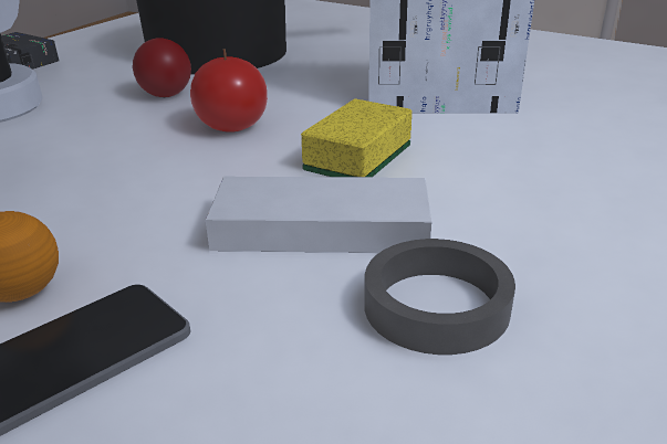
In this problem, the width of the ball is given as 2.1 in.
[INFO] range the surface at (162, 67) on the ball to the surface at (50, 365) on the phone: 15 in
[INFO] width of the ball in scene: 2.1 in
